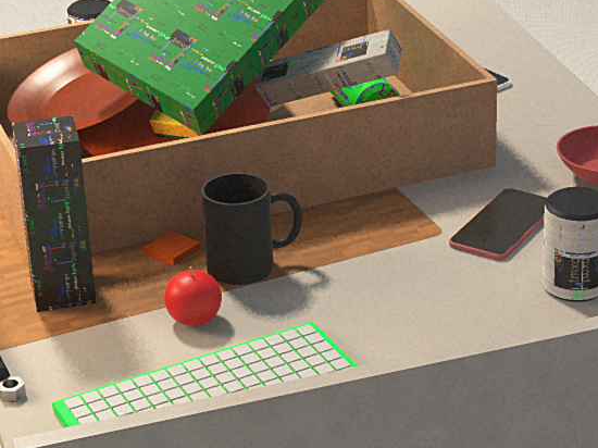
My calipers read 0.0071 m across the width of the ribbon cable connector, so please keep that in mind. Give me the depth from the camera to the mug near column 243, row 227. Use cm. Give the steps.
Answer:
Actual size ≈ 11.4 cm
Edges: (205, 230), (301, 224)
Size in the image = sqrt((301 - 205)^2 + (230 - 224)^2) = 96 px
Focal length ≈ 1880 px
Depth = focal length * actual size / size in the image = 1880 * 11.4 / 96 = 223.2 cm
